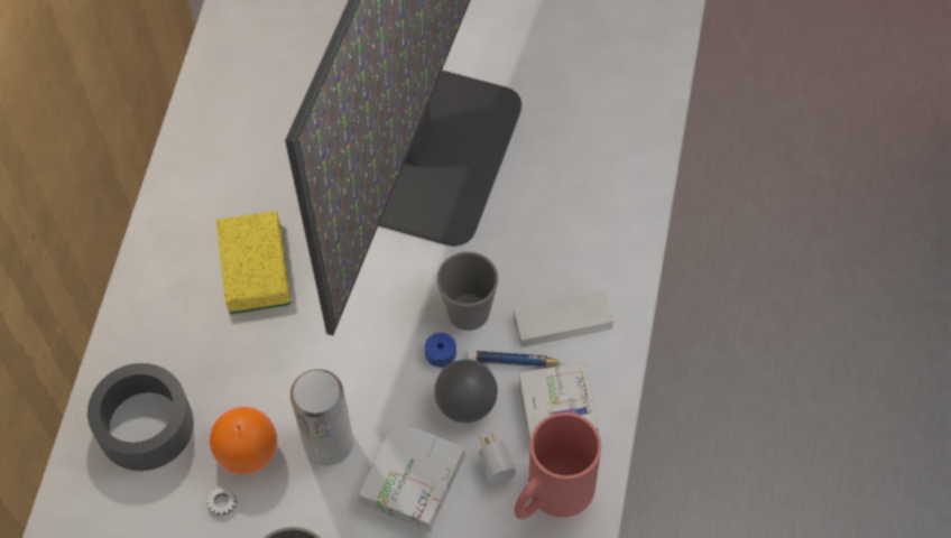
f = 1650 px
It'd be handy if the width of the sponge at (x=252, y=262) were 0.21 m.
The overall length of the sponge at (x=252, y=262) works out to 0.11 m.
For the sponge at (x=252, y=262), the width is 0.07 m.
